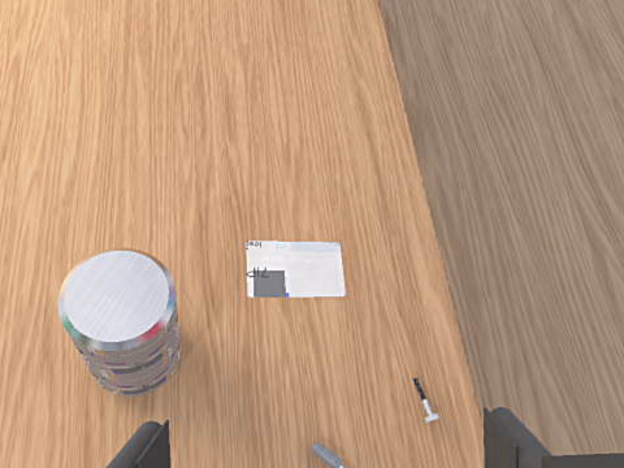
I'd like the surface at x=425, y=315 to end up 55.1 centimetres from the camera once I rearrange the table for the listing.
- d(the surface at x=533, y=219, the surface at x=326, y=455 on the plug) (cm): 118
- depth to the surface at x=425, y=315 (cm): 50.1
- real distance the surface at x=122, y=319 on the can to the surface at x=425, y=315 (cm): 27.4
